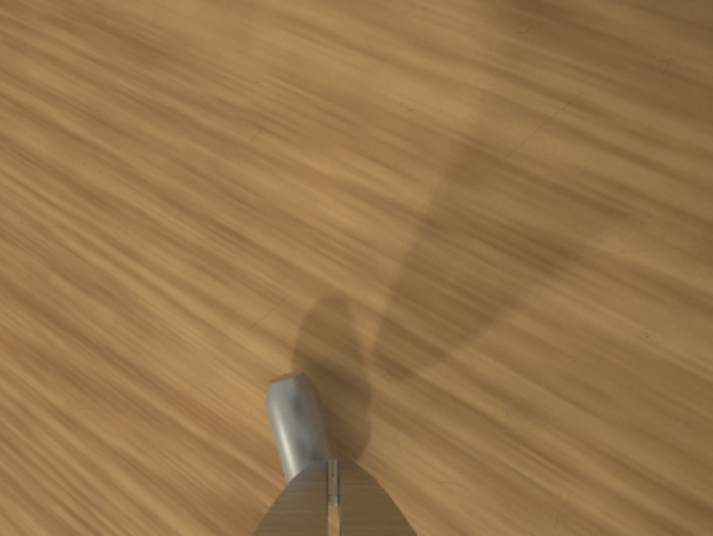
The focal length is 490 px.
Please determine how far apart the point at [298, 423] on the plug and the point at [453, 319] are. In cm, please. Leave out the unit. 6.8
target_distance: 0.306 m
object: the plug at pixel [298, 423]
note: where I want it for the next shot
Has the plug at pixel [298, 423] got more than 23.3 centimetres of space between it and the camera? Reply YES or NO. NO
